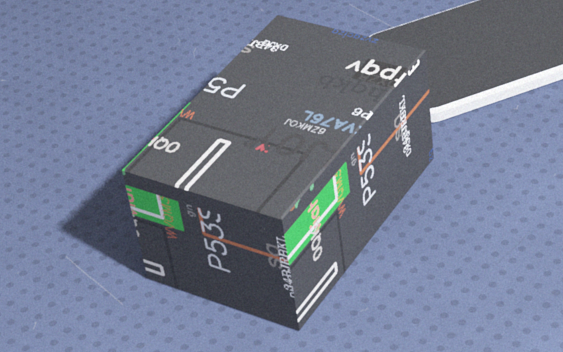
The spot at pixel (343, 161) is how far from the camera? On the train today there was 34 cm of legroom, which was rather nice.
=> 59.9 cm
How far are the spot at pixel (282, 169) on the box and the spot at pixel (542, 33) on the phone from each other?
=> 20.2 cm
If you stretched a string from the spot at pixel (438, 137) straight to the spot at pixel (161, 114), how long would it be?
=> 13.7 cm
